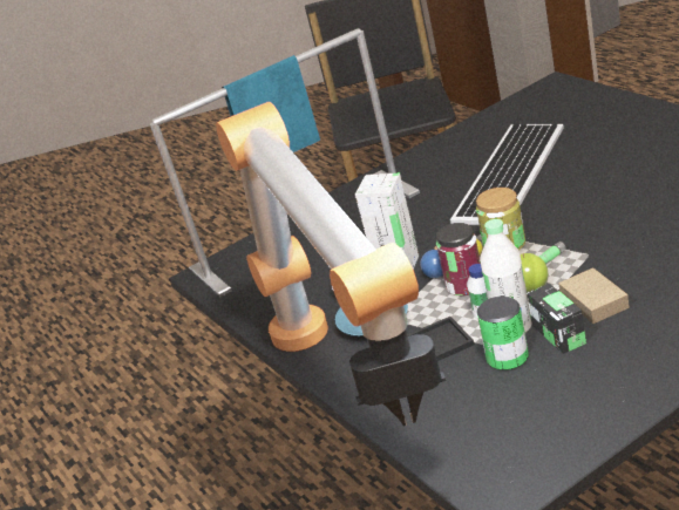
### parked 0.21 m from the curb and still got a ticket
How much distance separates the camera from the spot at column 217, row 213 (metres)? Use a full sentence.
The camera sees the spot at column 217, row 213 at a depth of 4.54 m.

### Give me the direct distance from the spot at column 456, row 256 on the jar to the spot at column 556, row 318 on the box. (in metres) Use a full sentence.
Taking depth into account, the spot at column 456, row 256 on the jar and the spot at column 556, row 318 on the box are 0.27 m apart.

